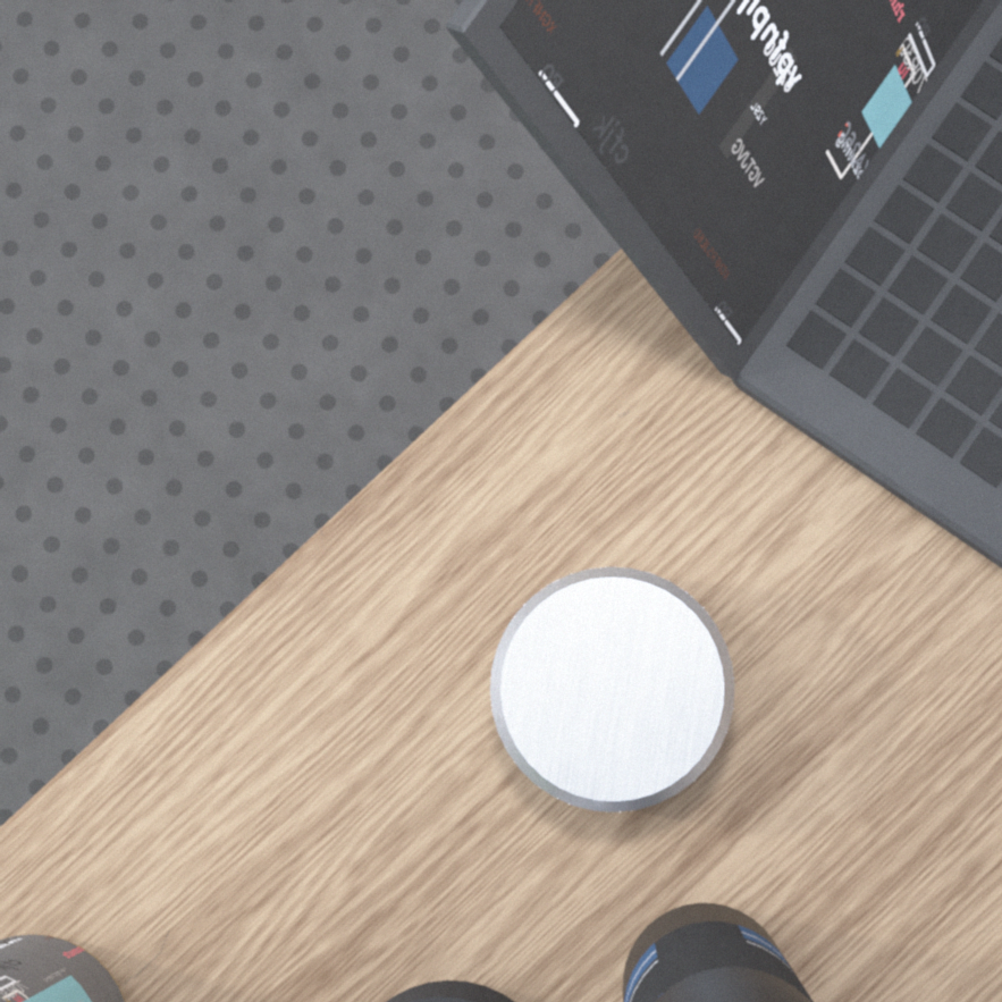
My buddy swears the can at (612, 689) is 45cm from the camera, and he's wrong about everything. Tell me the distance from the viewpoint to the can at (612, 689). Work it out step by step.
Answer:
Actual size ≈ 8.4 cm
Edge pixels: (503, 743), (721, 635)
Apparent size = √((721 − 503)² + (743 − 635)²) = 243 px
Focal length ≈ 1410 px
Distance from the camera = focal length × actual size / apparent size = 1410 × 8.4 / 243 = 48.7 cm
